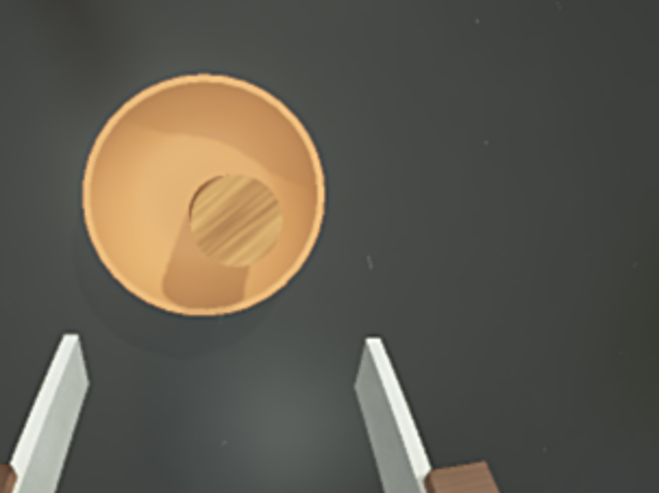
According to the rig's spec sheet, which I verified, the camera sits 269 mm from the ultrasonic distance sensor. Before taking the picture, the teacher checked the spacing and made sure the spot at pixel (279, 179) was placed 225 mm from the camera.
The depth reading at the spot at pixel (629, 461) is 389 mm.
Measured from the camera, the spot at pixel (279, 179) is 225 mm away.
